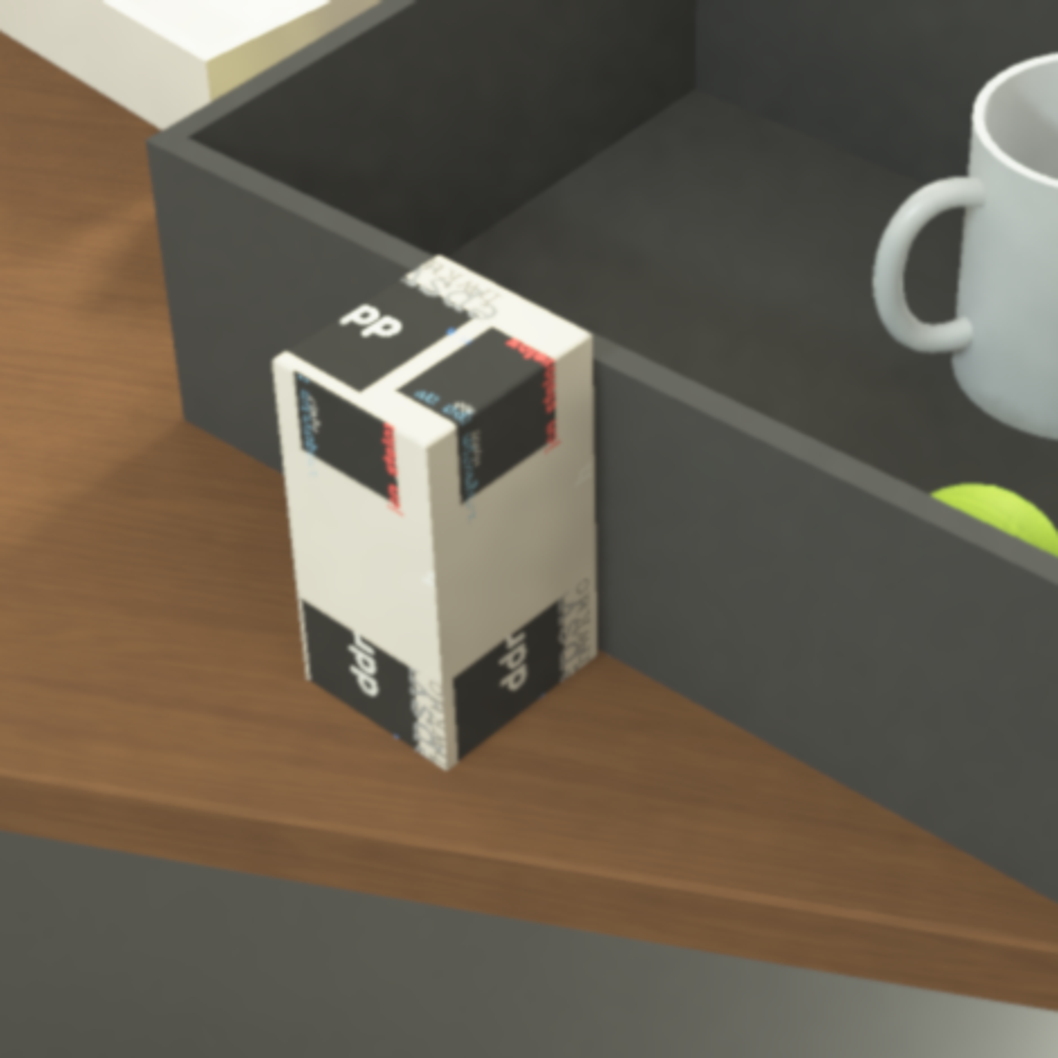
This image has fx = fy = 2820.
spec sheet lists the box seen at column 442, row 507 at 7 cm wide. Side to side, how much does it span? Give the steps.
Physical span ~ 7.0 cm (from the question)
No estimate is needed, so the answer is 7.0 cm.
